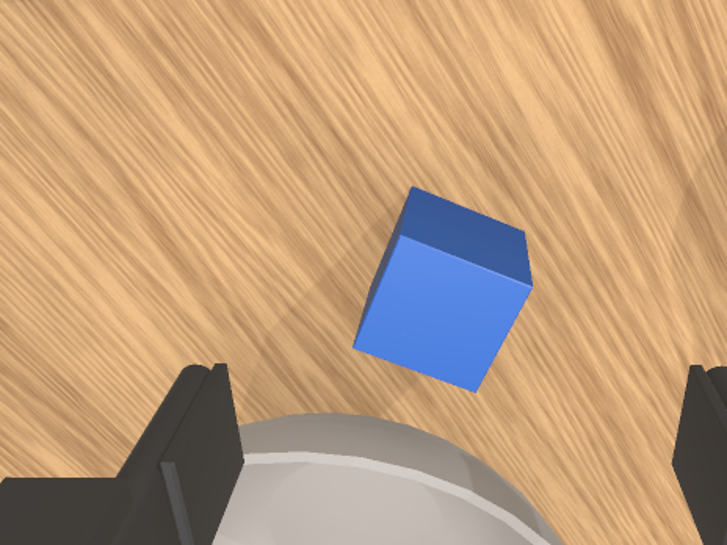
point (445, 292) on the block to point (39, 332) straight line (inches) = 5.1
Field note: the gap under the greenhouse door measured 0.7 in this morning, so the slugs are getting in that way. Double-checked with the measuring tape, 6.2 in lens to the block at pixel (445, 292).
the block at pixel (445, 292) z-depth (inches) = 6.2
